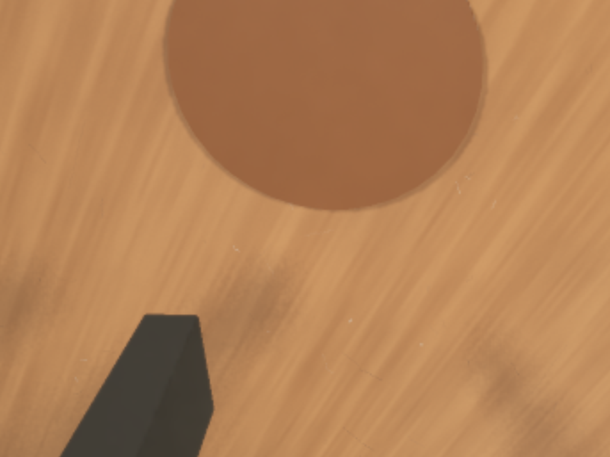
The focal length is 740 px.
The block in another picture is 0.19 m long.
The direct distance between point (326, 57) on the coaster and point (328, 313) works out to 0.097 m.
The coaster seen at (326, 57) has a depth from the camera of 0.212 m.
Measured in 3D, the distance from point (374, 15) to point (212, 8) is 0.045 m.
